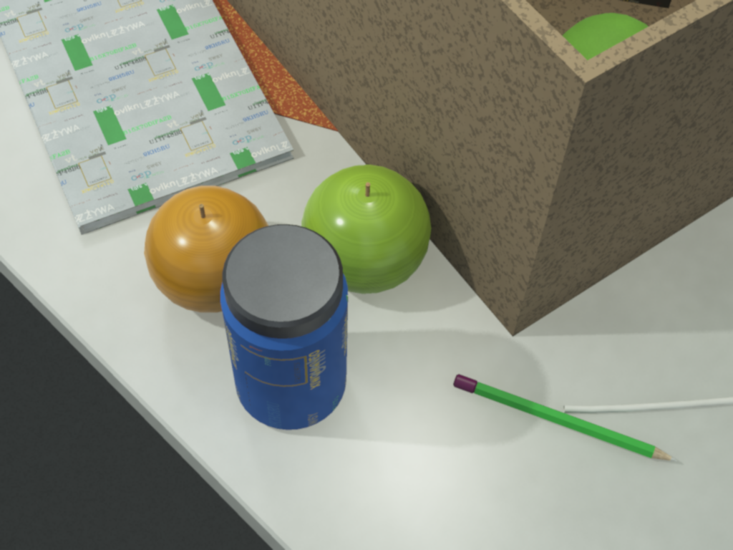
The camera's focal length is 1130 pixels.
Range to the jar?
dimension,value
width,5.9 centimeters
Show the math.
Physical span = 5.9 cm, as given
Edge pixels: (225, 327), (347, 327)
Apparent span = 347 - 225 = 122 px
Depth = focal length × physical span / apparent span = 1130 × 5.9 / 122 = 54.6 cm
